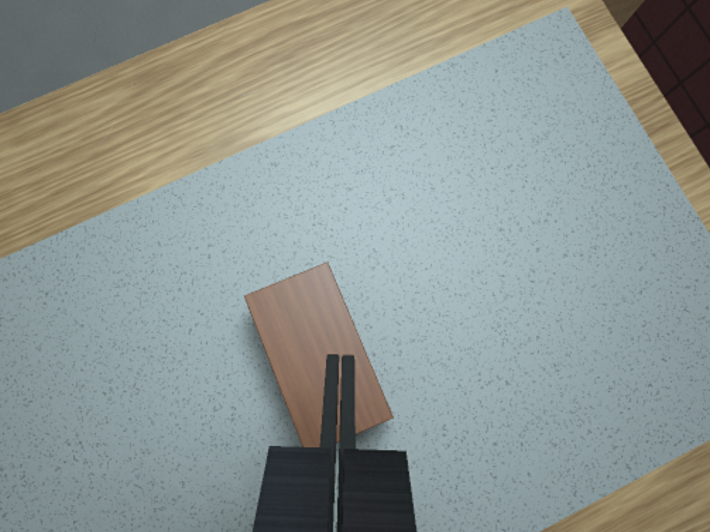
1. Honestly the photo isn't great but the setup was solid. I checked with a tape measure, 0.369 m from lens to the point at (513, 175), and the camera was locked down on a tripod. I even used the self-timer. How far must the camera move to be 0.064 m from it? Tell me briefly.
That comes to 0.305 m.
